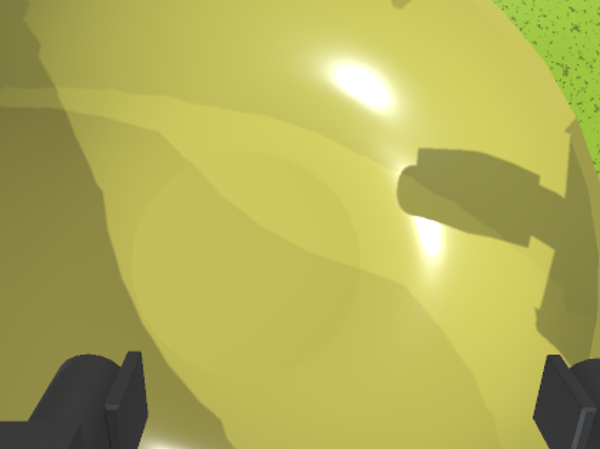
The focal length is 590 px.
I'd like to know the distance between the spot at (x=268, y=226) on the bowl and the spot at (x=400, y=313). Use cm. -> 4.9 cm
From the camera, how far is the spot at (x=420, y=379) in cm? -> 17.4 cm
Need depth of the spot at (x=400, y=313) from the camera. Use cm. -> 18.1 cm
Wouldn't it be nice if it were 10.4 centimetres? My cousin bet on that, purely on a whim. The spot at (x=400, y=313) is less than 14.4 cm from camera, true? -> No
